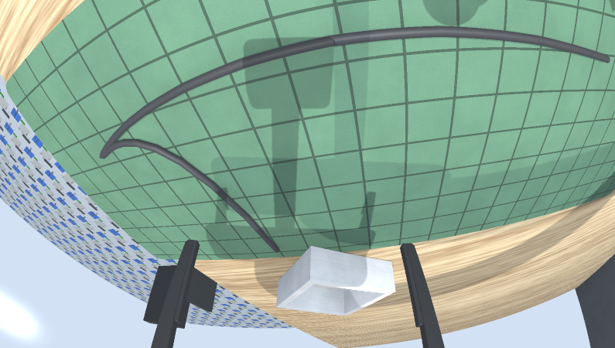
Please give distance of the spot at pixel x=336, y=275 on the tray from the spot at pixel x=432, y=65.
20.4 cm
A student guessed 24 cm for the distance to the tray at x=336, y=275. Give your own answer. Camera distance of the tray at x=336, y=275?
25.1 cm
